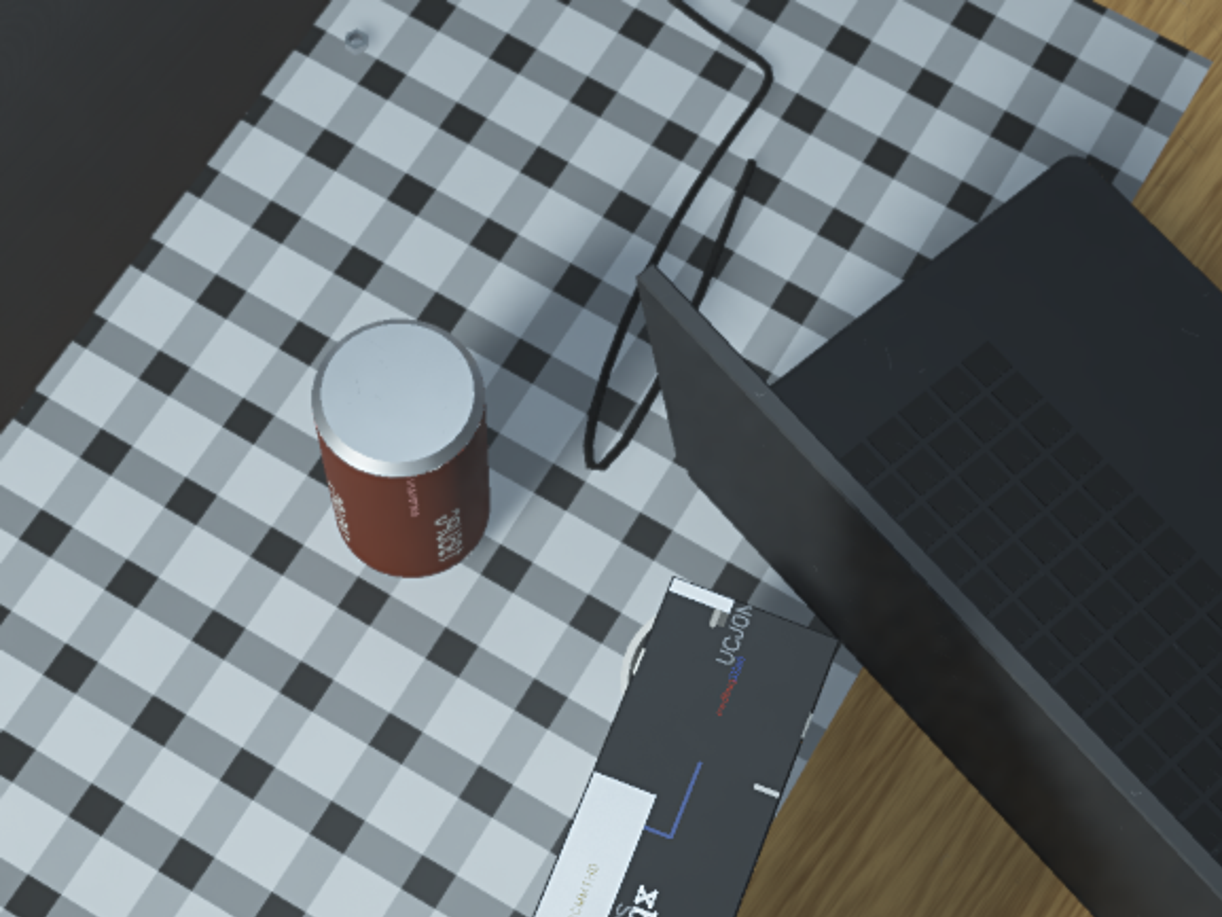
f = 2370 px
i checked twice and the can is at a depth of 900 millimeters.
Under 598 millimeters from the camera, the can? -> Nope.
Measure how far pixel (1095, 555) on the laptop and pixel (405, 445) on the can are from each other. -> 309 millimeters.
